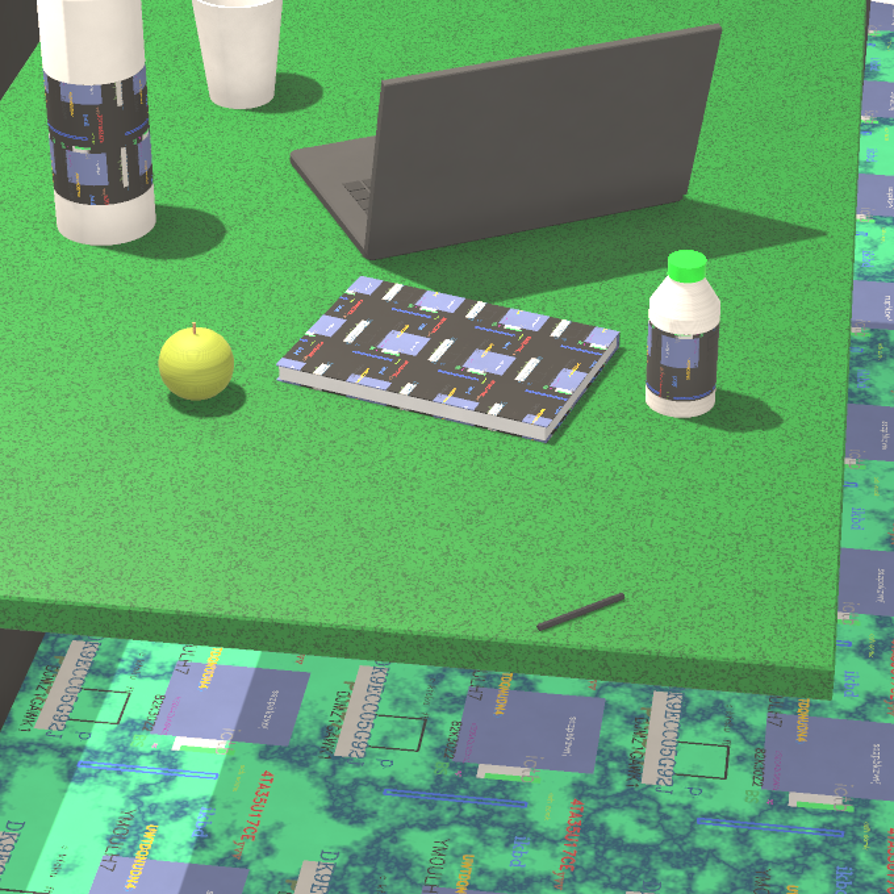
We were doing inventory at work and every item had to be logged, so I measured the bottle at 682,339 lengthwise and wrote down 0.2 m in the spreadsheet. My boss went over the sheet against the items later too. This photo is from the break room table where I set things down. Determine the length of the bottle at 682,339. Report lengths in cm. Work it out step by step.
Real span ~ 20.0 cm (as stated)
So the length is 20.0 cm.
